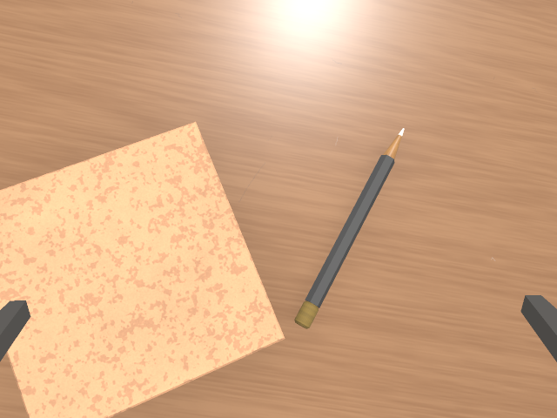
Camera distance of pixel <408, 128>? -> 26.7 cm
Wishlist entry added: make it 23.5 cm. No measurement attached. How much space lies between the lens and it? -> 26.7 cm
